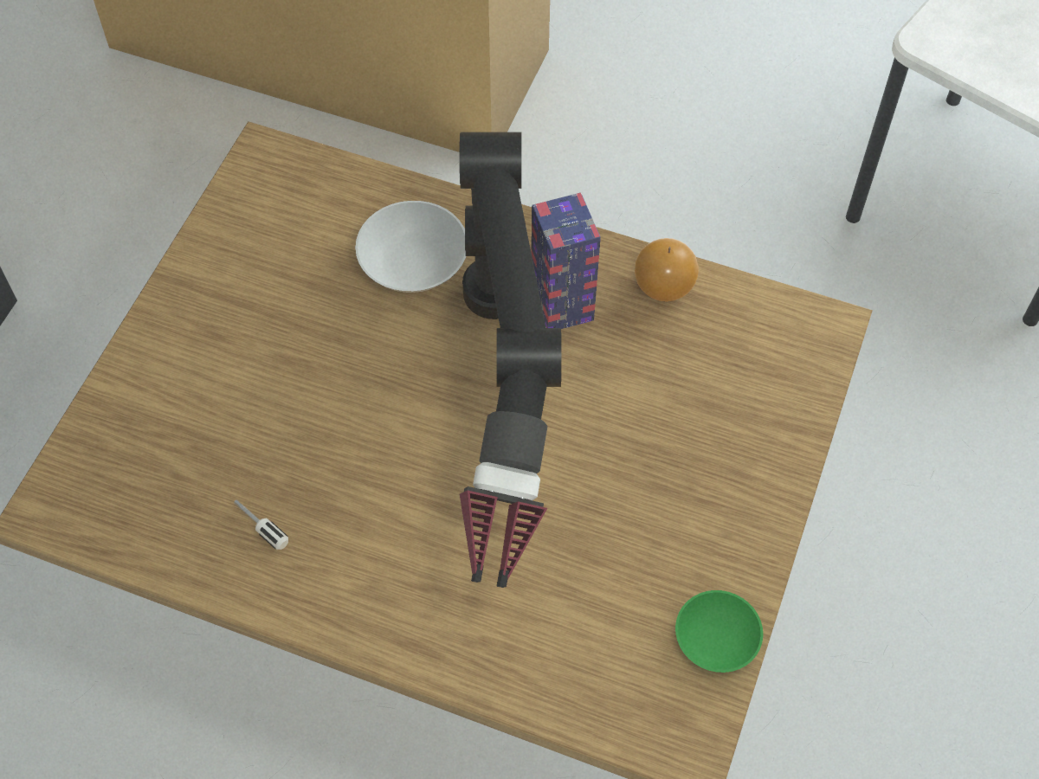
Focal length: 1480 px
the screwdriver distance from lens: 1.78 m
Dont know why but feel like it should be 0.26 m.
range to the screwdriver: 1.78 m
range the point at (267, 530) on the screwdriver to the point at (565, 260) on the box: 0.49 m
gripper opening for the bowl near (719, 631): 0.1 m
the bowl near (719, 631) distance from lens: 1.73 m
